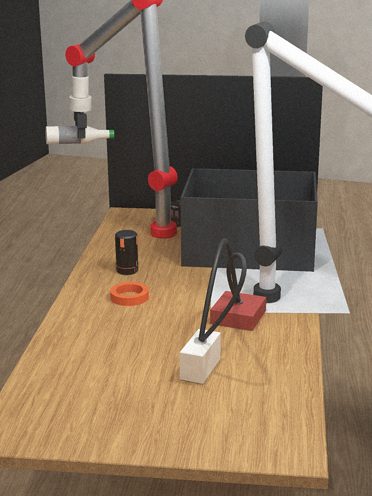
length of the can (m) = 0.13
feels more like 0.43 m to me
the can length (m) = 0.13
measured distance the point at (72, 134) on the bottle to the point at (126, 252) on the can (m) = 0.59
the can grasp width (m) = 0.06
